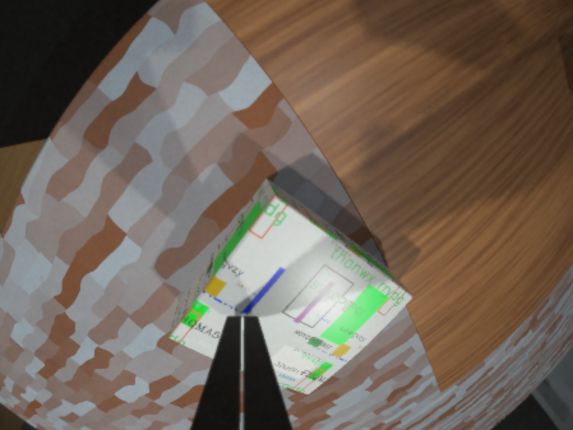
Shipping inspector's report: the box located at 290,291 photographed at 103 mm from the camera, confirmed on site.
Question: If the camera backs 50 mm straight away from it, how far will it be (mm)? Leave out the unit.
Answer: 153

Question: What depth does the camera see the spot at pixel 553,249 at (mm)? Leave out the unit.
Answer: 175

